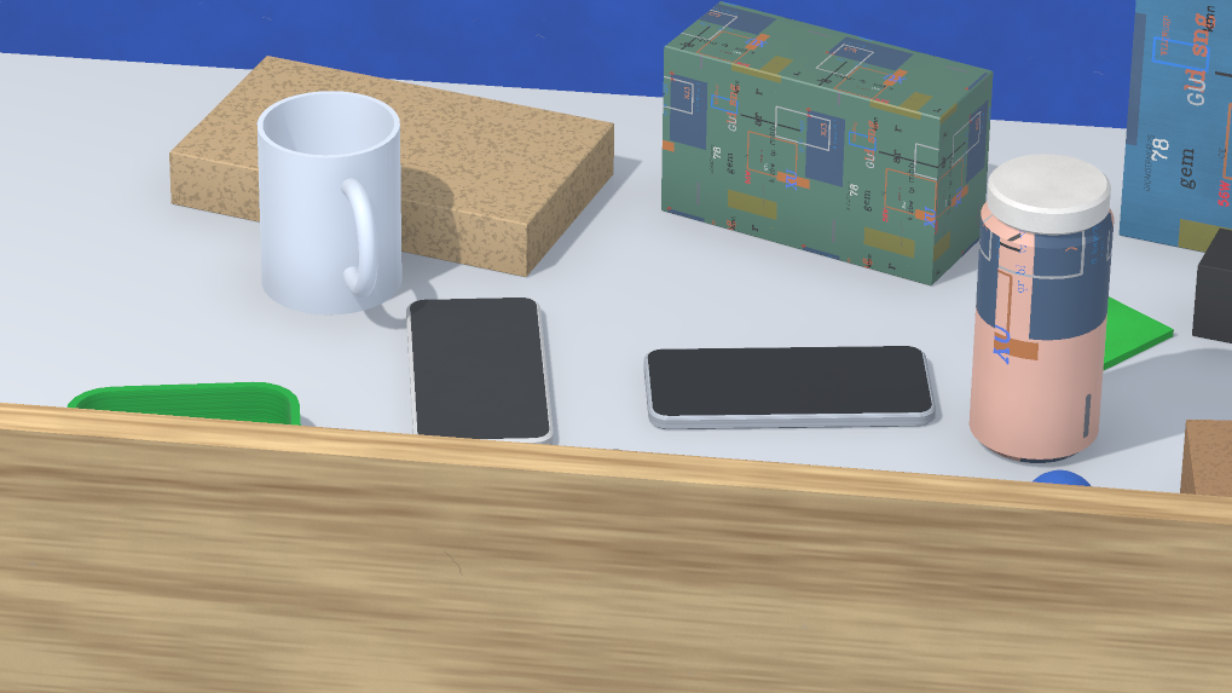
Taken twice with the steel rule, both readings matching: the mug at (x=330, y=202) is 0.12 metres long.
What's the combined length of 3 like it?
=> 0.36 metres
